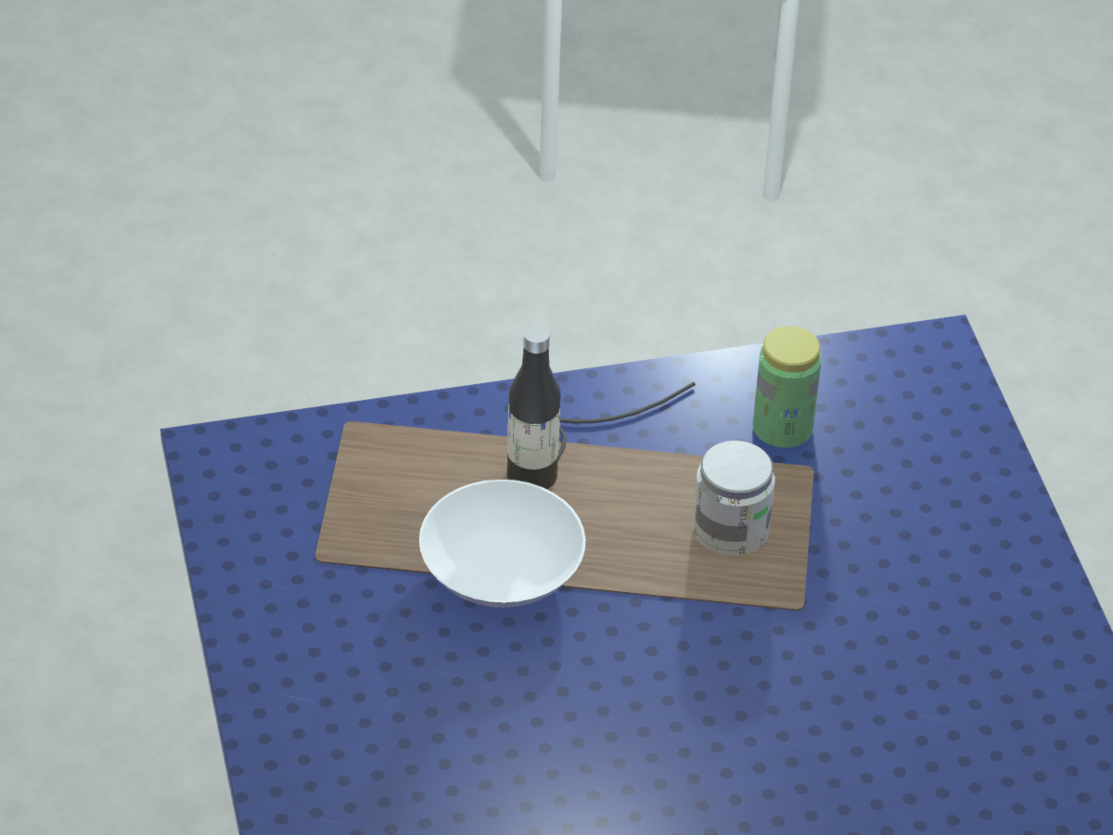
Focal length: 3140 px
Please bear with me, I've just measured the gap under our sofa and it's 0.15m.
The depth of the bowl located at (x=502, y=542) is 3.64m.
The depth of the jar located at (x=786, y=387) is 3.69m.
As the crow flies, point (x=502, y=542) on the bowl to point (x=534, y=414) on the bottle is 0.16m.
